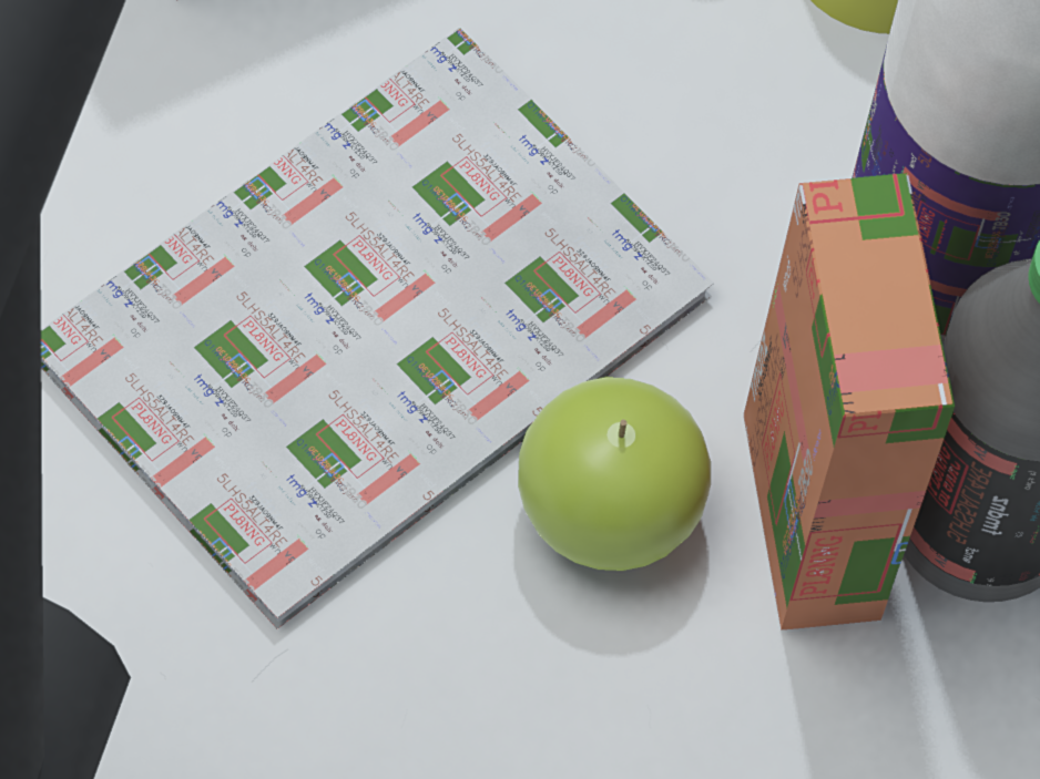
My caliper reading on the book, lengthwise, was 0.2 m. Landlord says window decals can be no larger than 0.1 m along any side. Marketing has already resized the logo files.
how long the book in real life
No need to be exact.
0.2 m
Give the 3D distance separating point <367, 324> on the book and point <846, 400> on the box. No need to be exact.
0.2 m
